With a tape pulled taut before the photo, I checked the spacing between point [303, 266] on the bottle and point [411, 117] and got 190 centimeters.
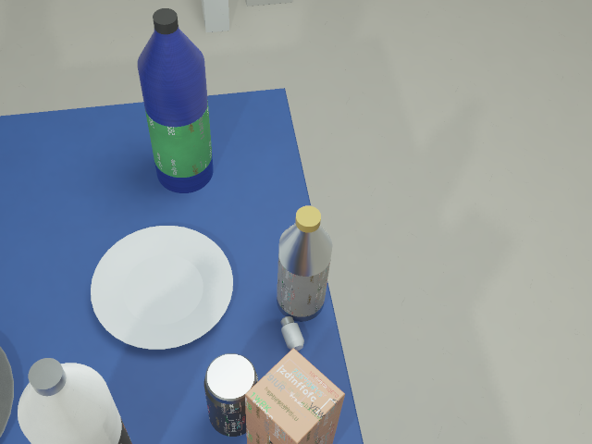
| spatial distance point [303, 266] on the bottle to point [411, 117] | 190 centimeters |
